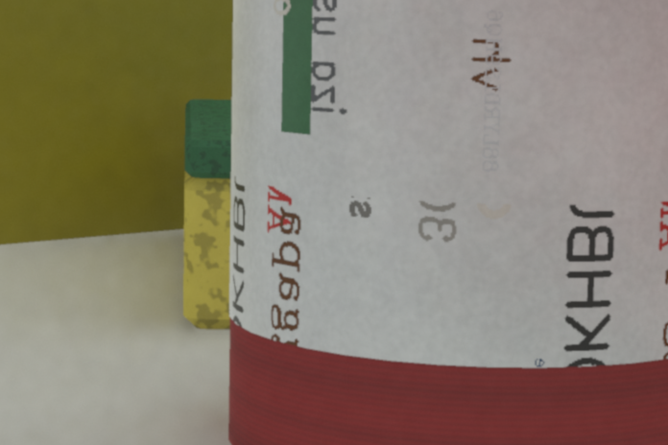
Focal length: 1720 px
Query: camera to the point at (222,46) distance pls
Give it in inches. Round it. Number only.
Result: 16
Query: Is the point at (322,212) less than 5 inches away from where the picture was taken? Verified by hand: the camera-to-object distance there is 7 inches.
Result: no
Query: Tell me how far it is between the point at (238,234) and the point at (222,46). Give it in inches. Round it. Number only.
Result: 8
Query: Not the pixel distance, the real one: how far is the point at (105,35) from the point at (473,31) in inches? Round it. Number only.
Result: 8
